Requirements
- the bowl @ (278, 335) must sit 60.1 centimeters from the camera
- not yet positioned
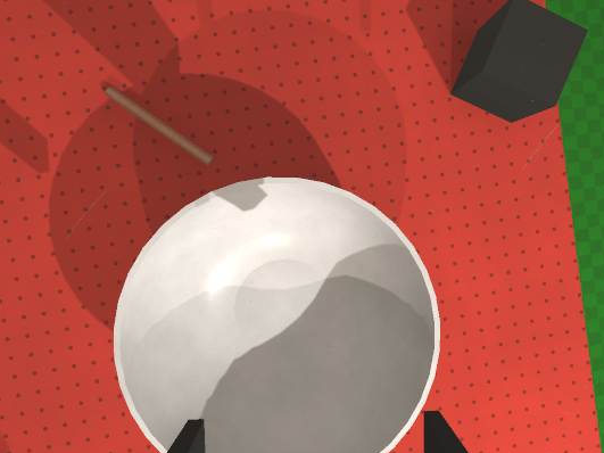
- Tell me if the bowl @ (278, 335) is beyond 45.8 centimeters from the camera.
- No
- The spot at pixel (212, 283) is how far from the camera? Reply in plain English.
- Close to 26 centimeters.
